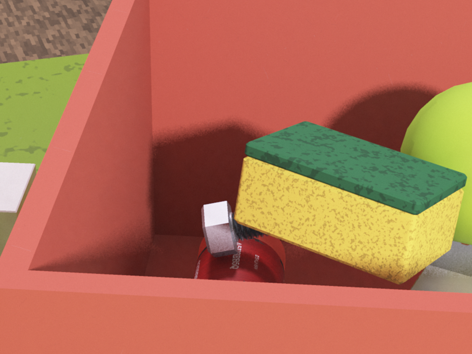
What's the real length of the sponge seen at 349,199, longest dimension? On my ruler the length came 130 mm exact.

130 mm

